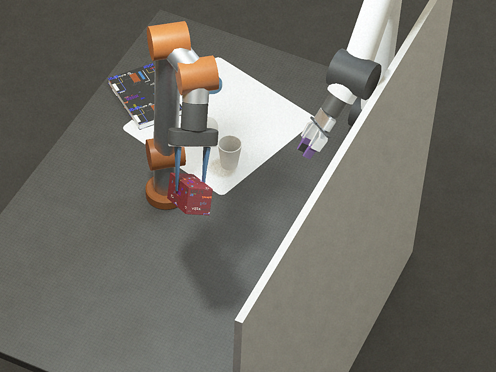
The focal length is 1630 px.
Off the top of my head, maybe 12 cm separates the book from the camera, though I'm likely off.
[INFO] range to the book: 501 cm.
